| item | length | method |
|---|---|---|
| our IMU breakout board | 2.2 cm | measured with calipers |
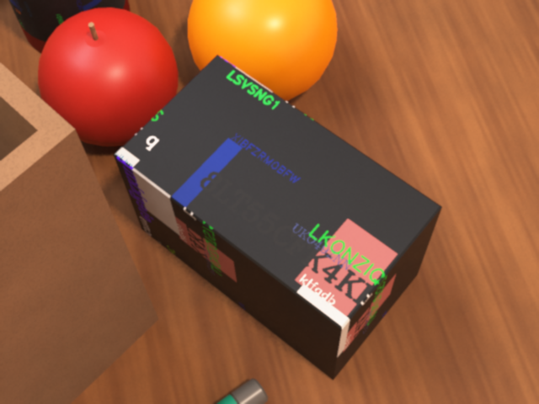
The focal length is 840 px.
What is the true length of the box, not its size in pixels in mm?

Roughly 135 mm

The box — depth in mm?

Roughly 333 mm

